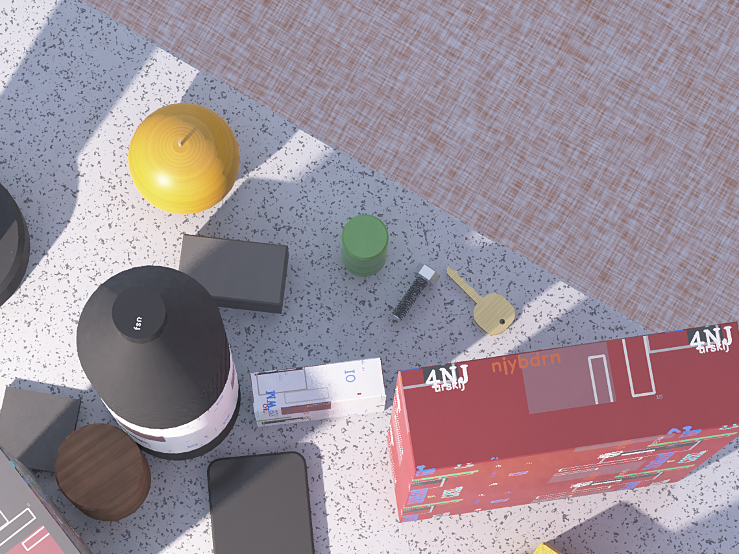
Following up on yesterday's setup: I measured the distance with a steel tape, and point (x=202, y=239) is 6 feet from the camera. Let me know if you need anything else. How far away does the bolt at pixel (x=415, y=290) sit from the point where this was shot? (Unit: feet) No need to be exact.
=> 6
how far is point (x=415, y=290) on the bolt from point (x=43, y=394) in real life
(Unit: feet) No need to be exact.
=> 1
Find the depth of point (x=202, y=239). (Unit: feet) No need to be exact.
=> 6
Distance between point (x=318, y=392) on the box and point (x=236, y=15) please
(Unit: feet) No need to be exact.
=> 4
